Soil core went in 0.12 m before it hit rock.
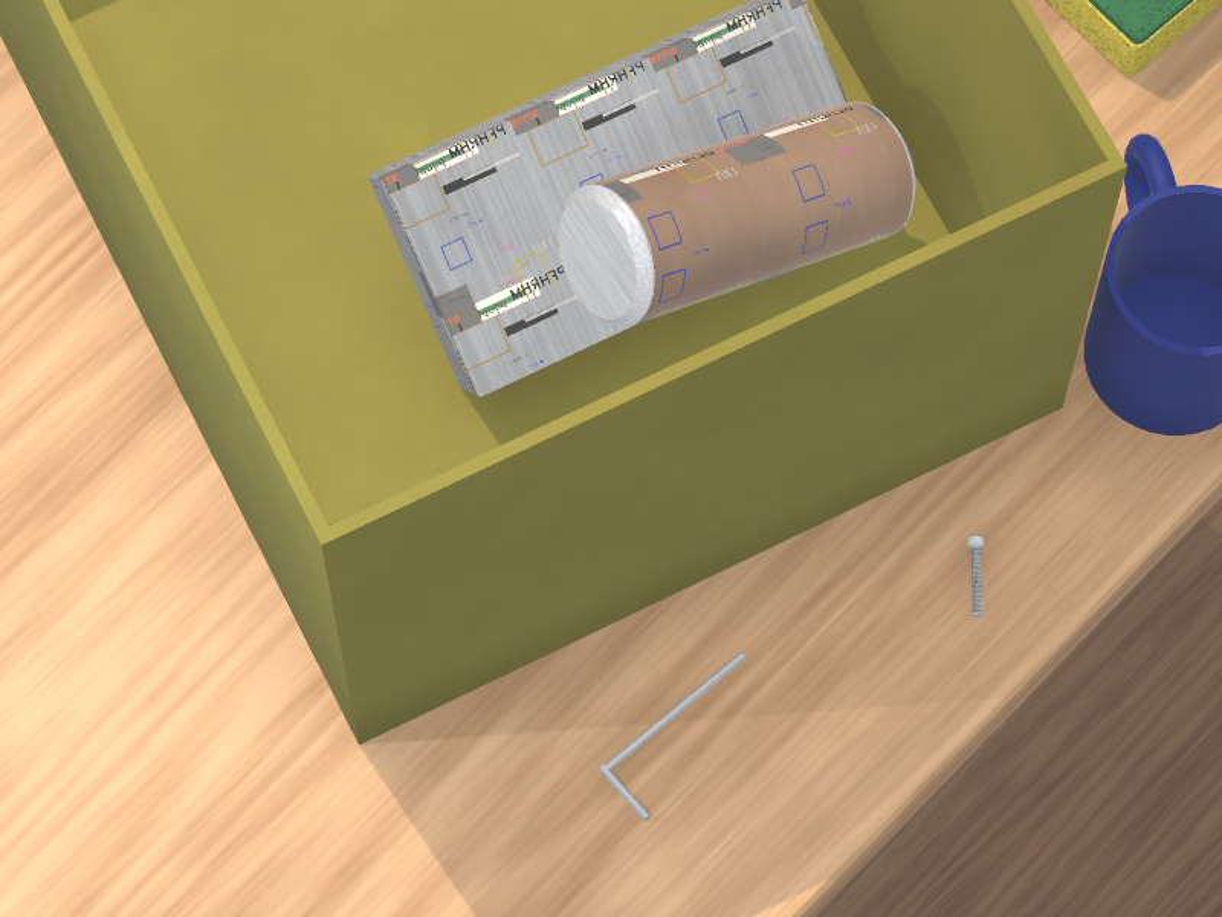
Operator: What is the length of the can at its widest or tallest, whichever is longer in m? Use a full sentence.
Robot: Along its longest axis, the can measures 0.14 m.
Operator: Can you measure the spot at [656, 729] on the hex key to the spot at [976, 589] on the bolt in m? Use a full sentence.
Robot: Measured point to point, the spot at [656, 729] on the hex key and the spot at [976, 589] on the bolt are 0.13 m apart.
